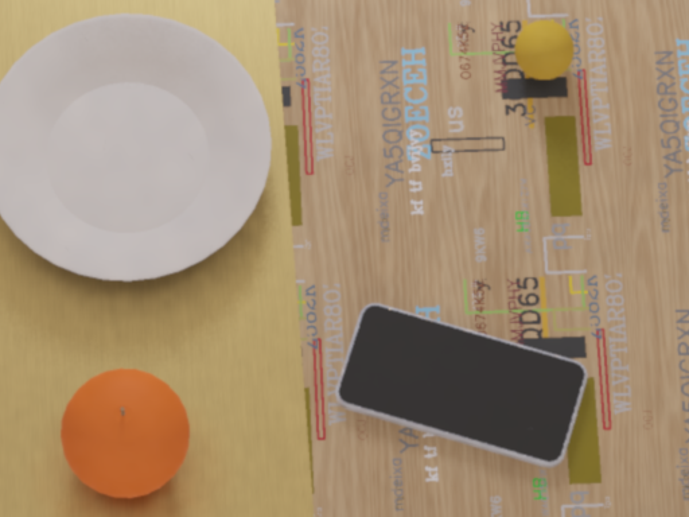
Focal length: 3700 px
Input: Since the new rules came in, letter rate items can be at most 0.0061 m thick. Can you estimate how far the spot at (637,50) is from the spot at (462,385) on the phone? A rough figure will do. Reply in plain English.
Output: Going straight from the spot at (462,385) on the phone to the spot at (637,50) covers 0.3 m.
